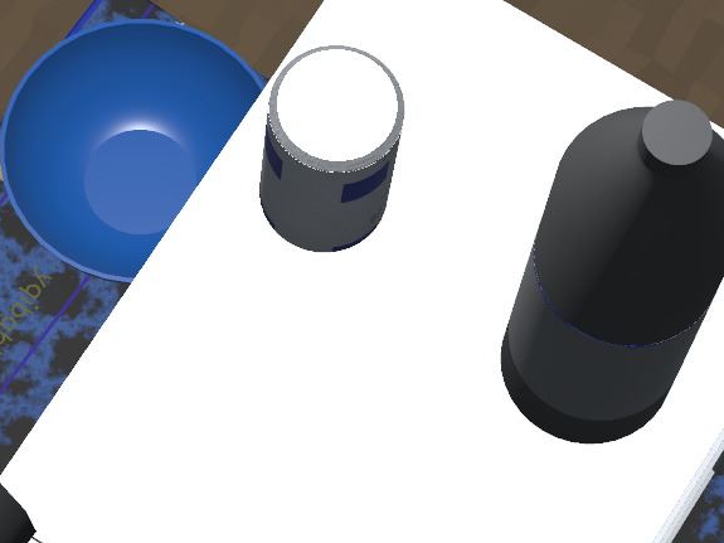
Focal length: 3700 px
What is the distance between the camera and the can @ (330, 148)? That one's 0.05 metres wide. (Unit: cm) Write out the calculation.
Actual size ~ 5.0 cm (as stated)
Edges: (265, 141), (395, 156)
Size in pixels = sqrt((395 - 265)**2 + (156 - 141)**2) = 131 px
Distance from the camera = focal length * actual size / size in pixels = 3700 * 5.0 / 131 = 141.2 cm
